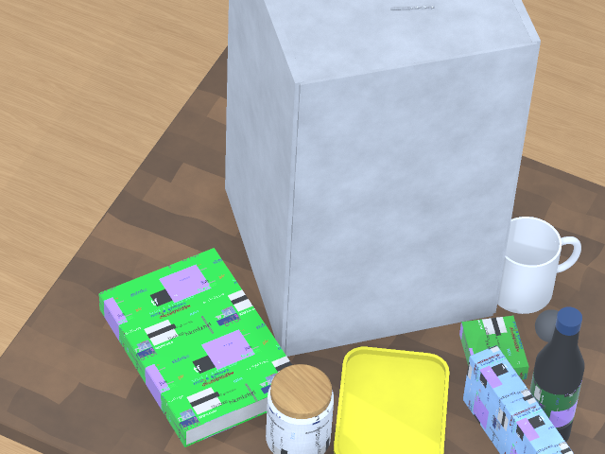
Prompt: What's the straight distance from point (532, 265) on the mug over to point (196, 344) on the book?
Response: 0.47 m

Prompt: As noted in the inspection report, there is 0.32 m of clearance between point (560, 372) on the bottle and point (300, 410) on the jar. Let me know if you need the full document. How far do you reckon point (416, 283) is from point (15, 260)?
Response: 1.44 m

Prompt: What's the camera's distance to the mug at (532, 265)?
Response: 3.12 m

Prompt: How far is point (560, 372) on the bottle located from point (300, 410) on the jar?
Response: 0.32 m

